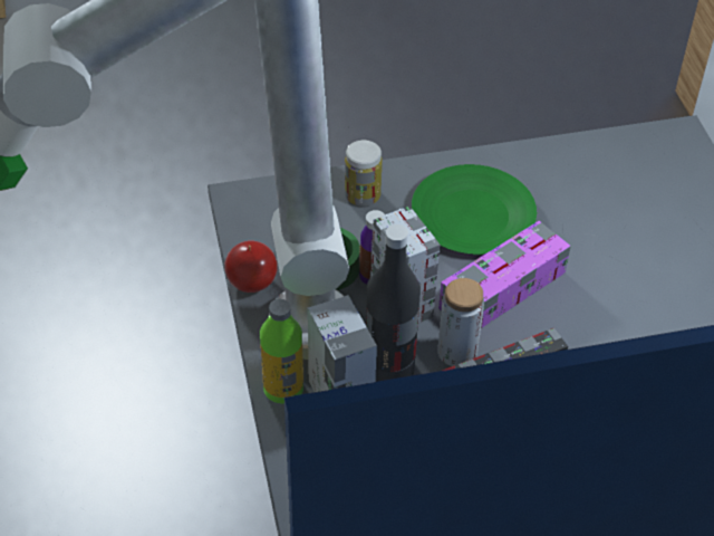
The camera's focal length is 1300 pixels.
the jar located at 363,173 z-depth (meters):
2.1
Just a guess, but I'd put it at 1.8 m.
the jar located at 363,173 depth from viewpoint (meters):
2.1
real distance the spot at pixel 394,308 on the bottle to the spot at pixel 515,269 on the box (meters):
0.3
